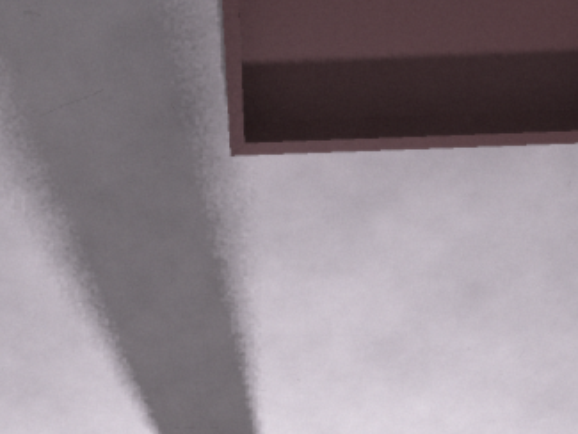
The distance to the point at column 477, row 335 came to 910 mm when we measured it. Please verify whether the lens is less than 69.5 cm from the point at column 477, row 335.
No.

